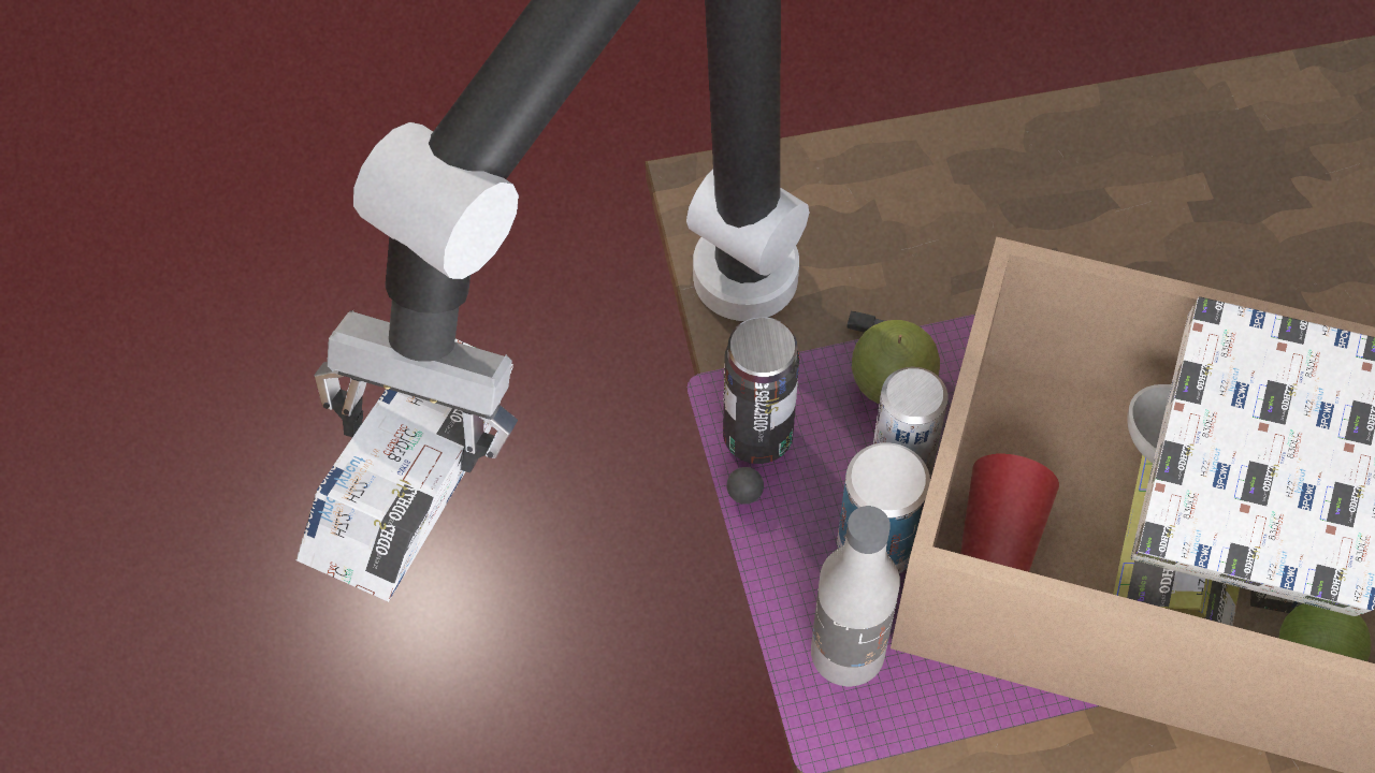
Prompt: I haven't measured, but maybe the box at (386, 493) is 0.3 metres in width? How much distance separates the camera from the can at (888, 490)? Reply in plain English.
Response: Roughly 1.53 metres from the viewpoint.

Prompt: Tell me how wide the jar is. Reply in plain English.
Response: I'd put it at 0.06 metres.

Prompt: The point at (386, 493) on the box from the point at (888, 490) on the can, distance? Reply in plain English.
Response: They're about 0.42 metres apart.

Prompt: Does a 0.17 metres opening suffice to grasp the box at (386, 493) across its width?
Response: Yes.

